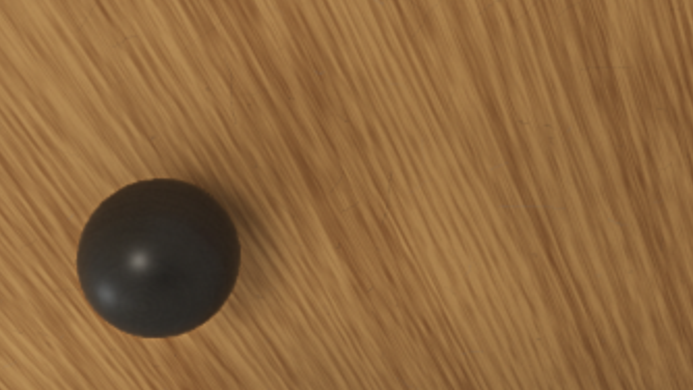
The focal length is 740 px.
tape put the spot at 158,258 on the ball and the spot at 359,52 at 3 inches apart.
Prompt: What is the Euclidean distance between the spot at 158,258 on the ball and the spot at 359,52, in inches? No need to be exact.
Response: It's 3 inches, as stated.

